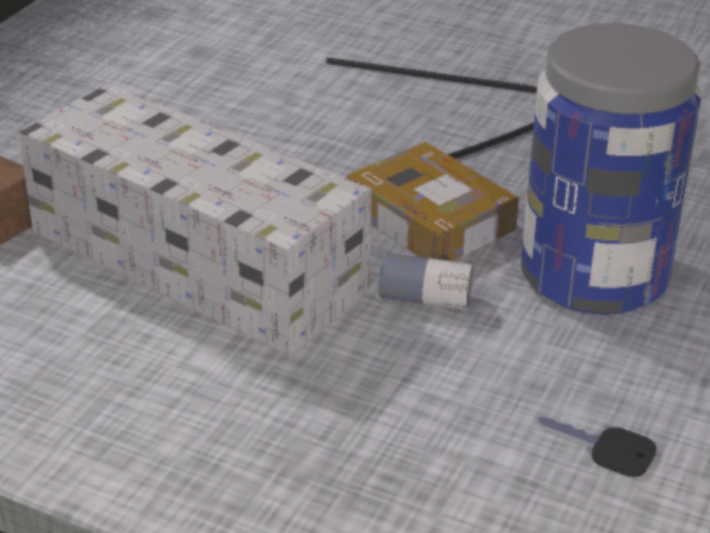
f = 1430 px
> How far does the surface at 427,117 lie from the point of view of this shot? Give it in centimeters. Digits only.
98.5
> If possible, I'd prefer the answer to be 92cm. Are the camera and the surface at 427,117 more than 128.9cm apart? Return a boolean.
false
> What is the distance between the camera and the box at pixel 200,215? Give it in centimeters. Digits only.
75.8
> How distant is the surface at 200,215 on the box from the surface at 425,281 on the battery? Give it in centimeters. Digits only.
13.1
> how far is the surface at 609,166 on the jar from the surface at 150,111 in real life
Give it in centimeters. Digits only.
27.6
